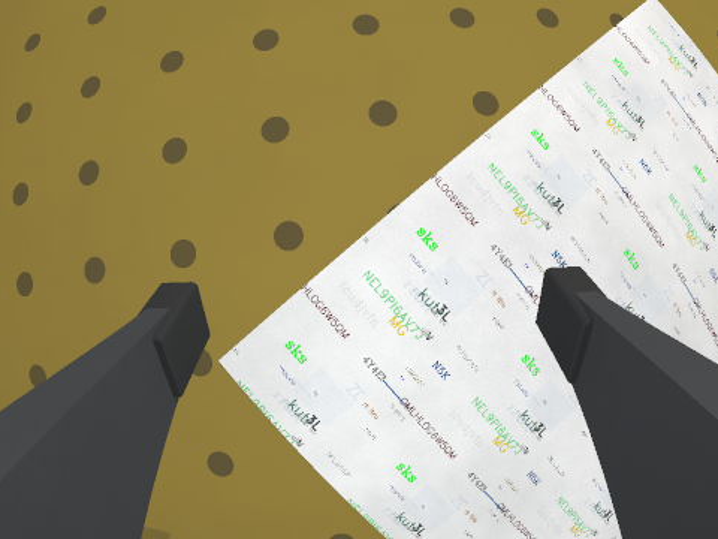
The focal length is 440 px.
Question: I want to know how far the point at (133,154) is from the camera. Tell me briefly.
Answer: Somewhere near 6.8 in.

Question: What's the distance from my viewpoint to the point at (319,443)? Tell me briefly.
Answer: Close to 6.6 in.

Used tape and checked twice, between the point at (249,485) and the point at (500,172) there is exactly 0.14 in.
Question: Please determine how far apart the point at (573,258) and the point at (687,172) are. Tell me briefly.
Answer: Somewhere around 3.3 in.

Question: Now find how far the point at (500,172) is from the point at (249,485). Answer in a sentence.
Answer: Roughly 6.6 in. The 0.14 in figure must have the wrong number or unit.

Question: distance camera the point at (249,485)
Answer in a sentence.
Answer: The depth is 6.6 in.

